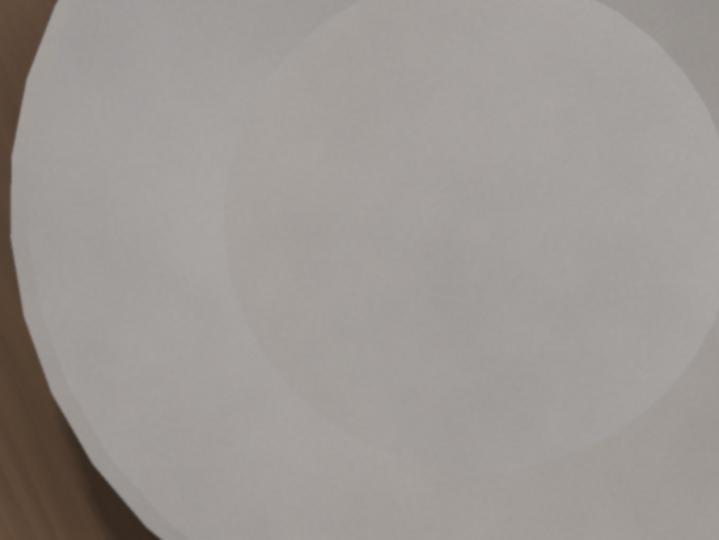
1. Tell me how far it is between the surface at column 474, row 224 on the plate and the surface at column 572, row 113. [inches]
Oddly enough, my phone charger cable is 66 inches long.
1.1 inches
